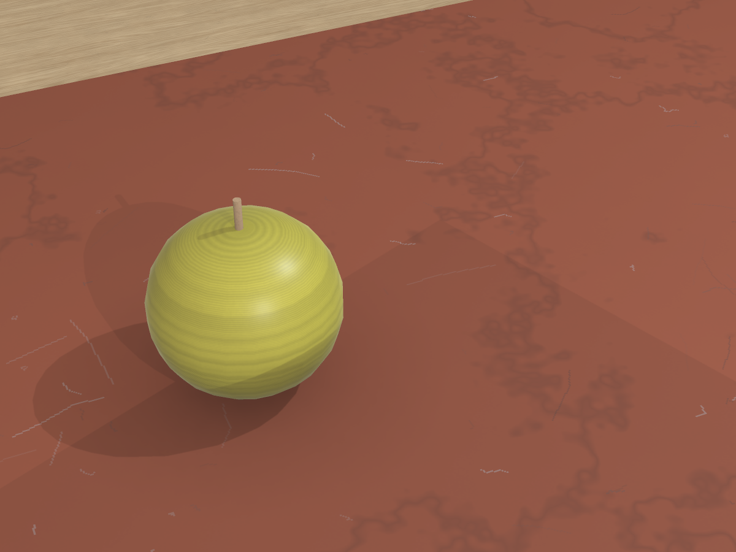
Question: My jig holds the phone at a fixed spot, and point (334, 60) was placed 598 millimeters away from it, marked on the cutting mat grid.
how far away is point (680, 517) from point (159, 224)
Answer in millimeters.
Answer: About 220 millimeters

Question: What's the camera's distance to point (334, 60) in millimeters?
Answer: 598 millimeters

